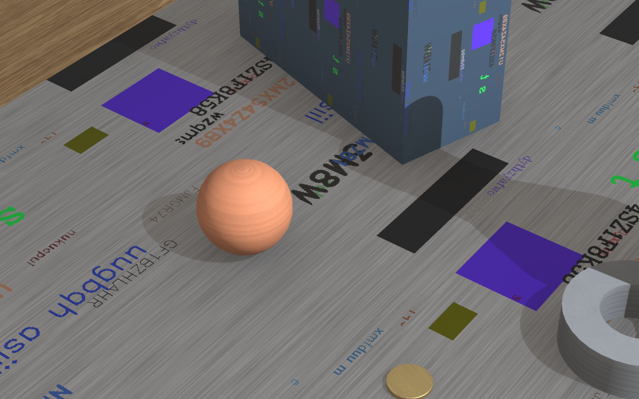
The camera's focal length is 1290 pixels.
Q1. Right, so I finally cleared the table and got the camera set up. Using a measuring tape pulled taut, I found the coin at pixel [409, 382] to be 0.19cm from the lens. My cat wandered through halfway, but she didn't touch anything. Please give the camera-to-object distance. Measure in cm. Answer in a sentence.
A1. 0.19cm can't be right. It looks like about 51.7cm.

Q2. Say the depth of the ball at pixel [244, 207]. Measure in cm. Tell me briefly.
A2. 55.2cm from the camera.

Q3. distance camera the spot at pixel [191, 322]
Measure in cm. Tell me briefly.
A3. 54.8cm or so.

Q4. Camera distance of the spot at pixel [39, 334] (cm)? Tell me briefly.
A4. Looks like 54.3cm.

